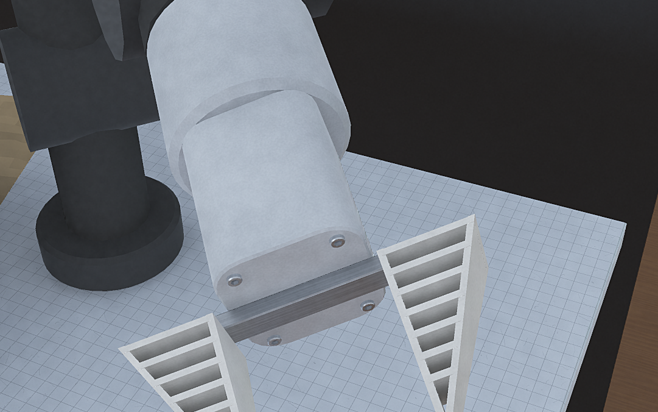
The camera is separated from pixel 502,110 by 109.9 cm.
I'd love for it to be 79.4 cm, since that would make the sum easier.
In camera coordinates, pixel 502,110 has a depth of 109.9 cm.
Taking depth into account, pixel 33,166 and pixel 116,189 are 19.6 cm apart.
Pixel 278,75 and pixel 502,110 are 79.5 cm apart.
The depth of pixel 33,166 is 90.3 cm.
